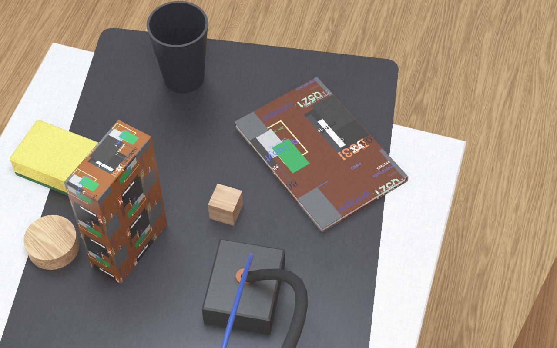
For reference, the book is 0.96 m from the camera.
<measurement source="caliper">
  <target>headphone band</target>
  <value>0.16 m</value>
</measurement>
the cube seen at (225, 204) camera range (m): 0.91
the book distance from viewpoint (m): 0.96
